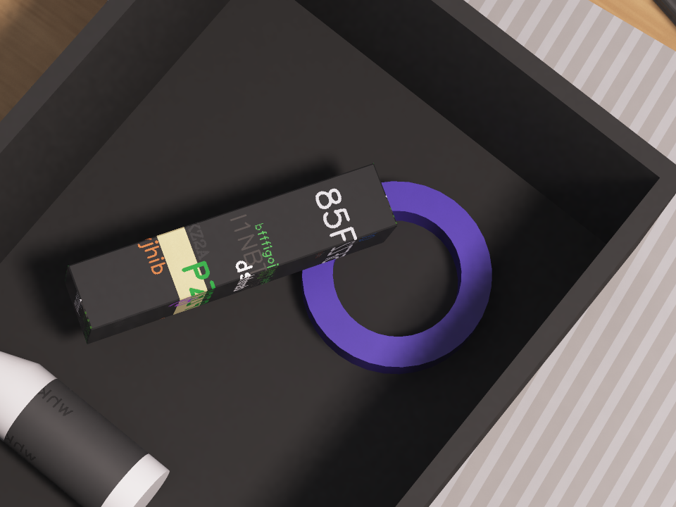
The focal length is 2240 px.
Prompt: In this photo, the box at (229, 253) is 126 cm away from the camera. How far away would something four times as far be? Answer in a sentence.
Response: Going by the figure you gave, it's 504 cm.

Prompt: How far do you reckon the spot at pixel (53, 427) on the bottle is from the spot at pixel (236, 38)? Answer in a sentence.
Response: It comes to 27 cm.

